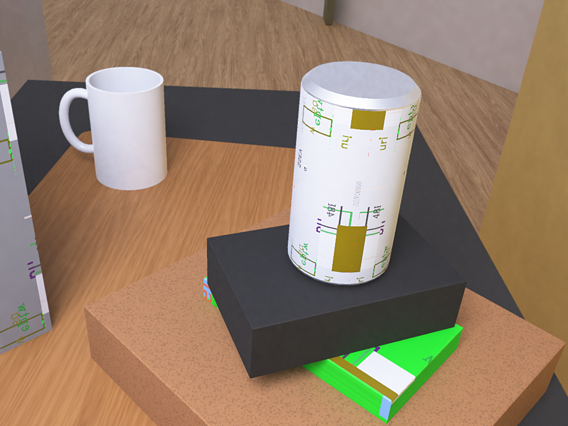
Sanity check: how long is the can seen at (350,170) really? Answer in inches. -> 5.2 inches
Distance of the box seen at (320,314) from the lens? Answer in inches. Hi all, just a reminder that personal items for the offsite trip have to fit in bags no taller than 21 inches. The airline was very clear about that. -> 14 inches
